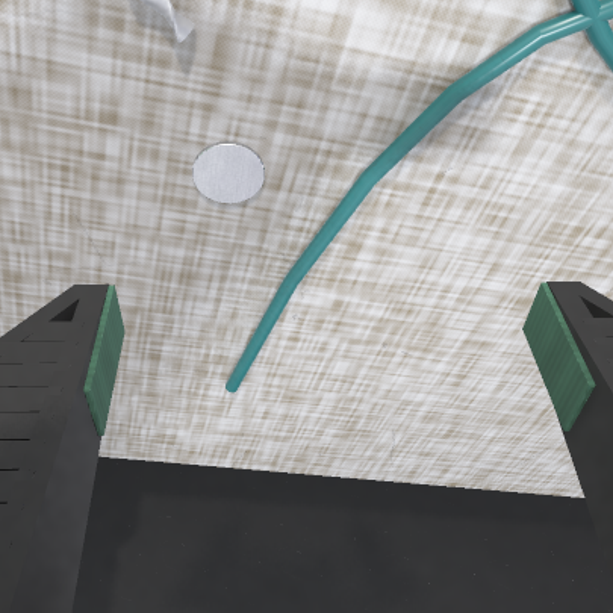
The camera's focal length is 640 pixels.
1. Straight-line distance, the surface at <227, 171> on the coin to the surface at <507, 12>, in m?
0.092
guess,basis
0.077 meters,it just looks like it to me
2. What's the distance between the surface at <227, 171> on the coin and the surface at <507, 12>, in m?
0.092
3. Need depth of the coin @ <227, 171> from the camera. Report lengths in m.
0.201
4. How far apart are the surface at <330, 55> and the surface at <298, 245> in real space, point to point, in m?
0.073
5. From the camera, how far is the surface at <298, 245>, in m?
0.23
